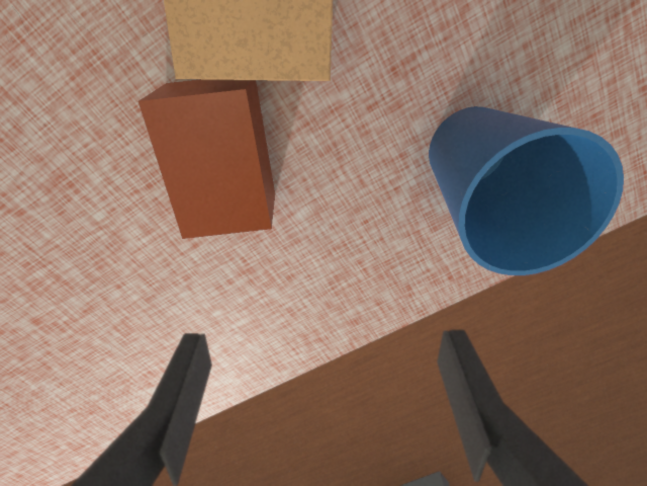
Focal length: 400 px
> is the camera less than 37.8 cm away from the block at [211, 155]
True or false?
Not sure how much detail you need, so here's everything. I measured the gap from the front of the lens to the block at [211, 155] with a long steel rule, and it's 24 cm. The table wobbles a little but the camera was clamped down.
True.
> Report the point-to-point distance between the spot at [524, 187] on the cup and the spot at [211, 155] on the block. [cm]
21.1 cm.
